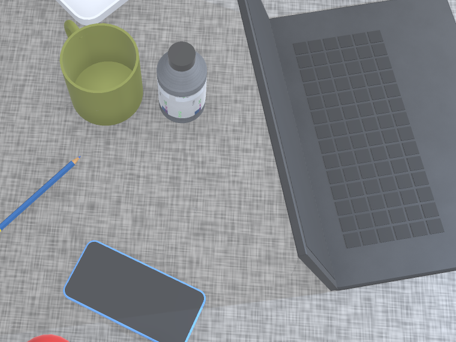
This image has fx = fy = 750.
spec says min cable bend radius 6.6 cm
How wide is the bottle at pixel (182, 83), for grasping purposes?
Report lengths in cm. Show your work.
Distance ≈ 83.3 cm
Endpoints: (157, 82), (206, 82)
Apparent size = 206 - 157 = 49 px
Actual size = distance × apparent size / focal length = 83.3 × 49 / 750 = 5.4 cm
